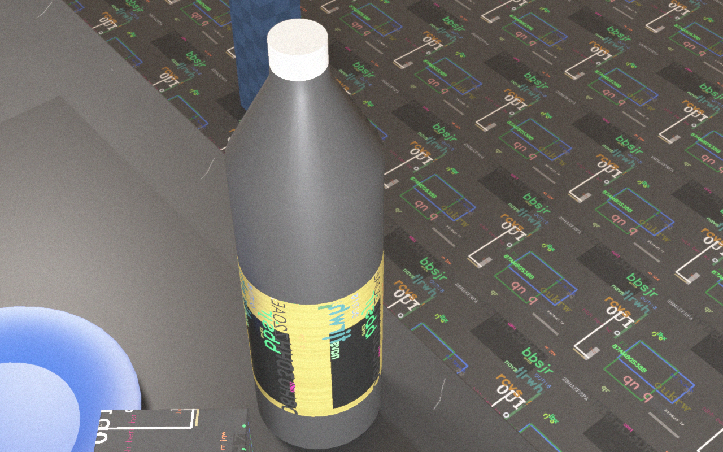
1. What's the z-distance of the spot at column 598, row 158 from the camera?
2181mm.
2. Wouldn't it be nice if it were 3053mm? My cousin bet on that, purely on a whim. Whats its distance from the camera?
Somewhere near 2181mm.
